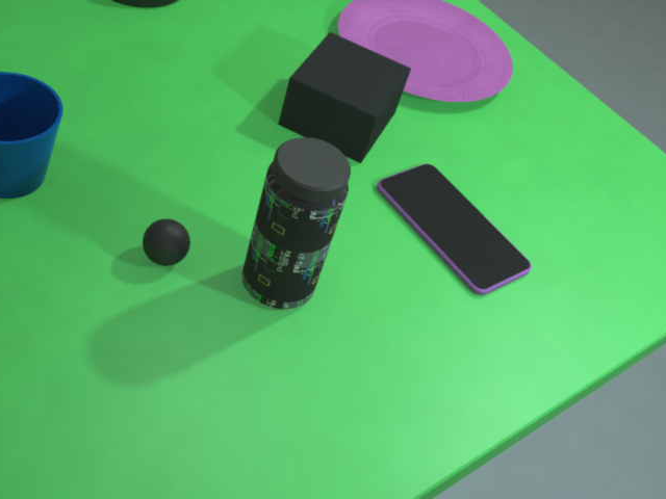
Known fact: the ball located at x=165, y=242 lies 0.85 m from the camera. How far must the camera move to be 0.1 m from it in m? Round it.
0.75 m
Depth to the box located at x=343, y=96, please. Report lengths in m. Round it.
1.01 m
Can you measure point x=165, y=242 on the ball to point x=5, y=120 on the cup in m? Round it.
0.22 m
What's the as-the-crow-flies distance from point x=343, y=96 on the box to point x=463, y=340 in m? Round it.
0.3 m
